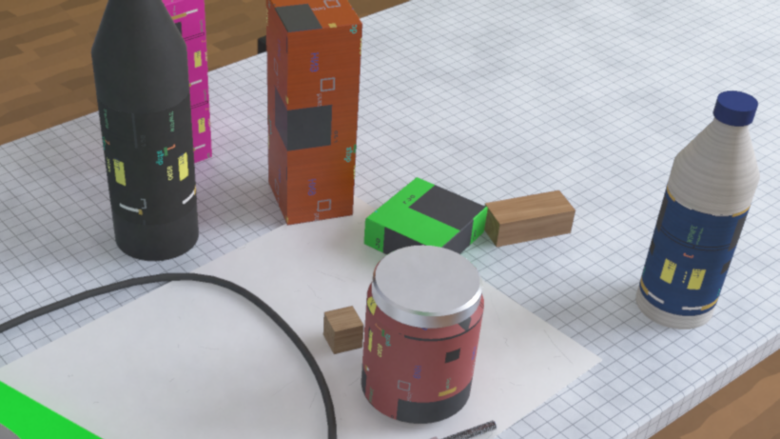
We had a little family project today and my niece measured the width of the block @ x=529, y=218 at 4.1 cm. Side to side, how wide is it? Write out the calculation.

True span = 4.1 cm (from the question)
No estimate is needed, so the answer is 4.1 cm.
